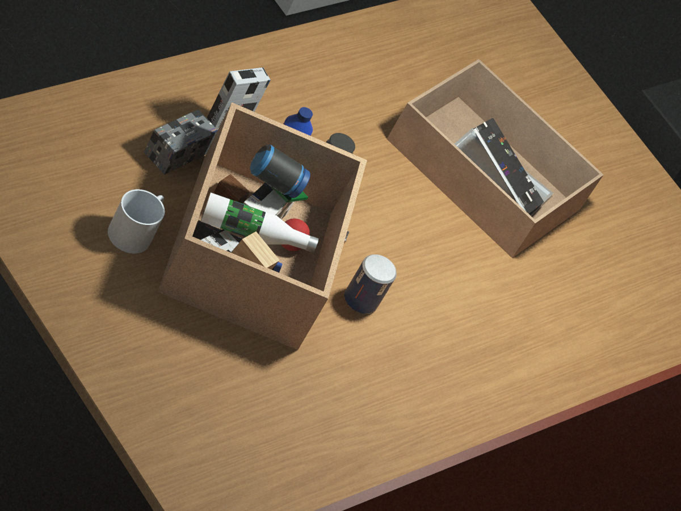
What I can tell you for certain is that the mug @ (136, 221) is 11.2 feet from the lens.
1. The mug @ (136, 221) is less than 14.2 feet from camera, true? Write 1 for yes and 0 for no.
1
